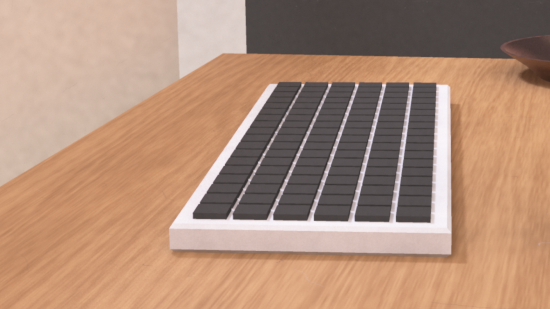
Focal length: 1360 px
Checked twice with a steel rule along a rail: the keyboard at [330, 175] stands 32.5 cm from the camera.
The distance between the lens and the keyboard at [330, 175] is 32.5 cm.
